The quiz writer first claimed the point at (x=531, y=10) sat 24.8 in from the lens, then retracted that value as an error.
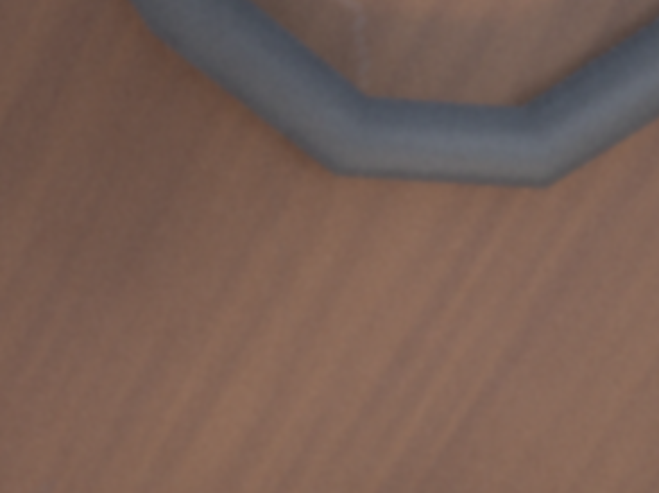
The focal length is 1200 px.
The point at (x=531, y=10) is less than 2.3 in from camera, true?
Nope

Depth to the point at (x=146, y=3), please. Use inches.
3.4 in

